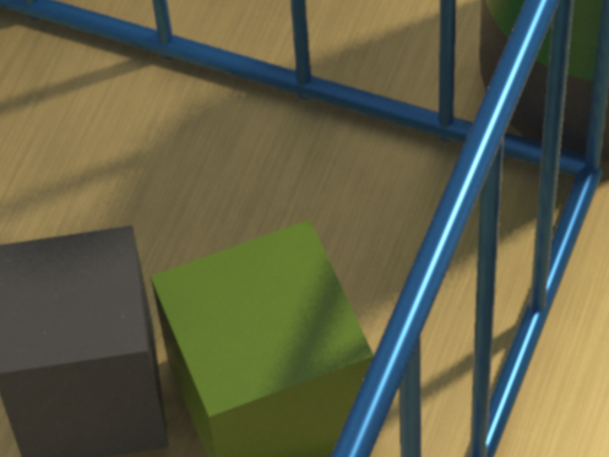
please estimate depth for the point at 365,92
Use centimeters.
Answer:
66 cm
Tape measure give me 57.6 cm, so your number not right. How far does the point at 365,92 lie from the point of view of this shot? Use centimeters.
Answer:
57.6 cm
